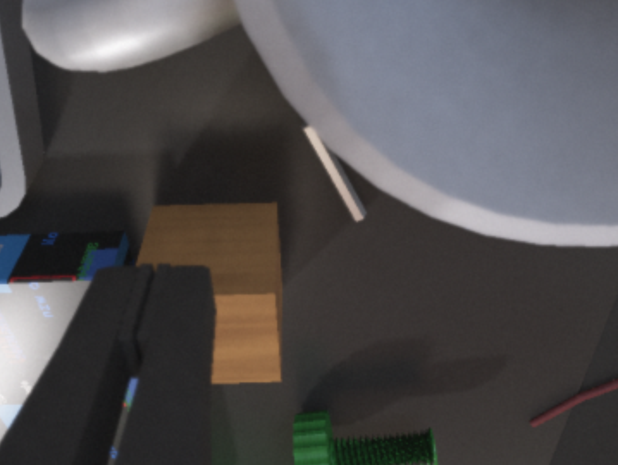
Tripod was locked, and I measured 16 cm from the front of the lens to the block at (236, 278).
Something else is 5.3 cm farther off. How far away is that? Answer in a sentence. That comes to 21.3 cm.
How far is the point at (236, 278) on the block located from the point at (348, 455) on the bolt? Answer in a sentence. Going straight from the point at (236, 278) on the block to the point at (348, 455) on the bolt covers 12.2 cm.
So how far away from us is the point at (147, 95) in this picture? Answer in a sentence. Measured from the camera, the point at (147, 95) is 16 cm away.
